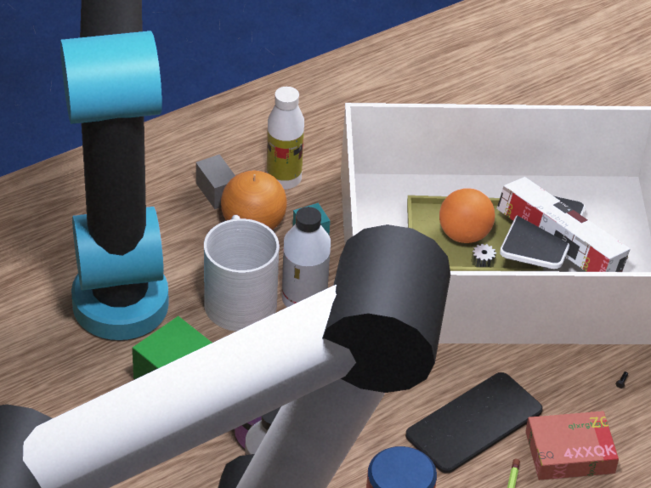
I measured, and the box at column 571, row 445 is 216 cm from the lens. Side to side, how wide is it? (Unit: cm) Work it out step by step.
Distance = 216.0 cm (your figure)
Edge pixels: (530, 449), (613, 441)
Size in the image = sqrt((613 - 530)^2 + (449 - 441)^2) = 83 px
Focal length ≈ 1900 px
Physical size = distance * size in the image / focal length = 216.0 * 83 / 1900 = 9.4 cm
